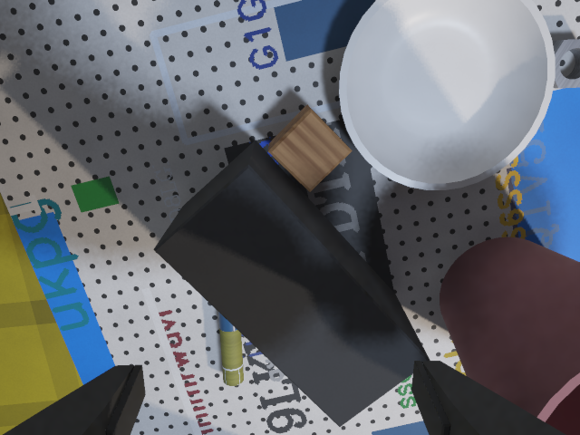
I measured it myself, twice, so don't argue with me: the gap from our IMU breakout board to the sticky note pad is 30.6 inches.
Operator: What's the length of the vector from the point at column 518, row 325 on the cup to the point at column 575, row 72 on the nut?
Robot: about 4.7 inches
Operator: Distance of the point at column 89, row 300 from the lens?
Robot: about 9.4 inches
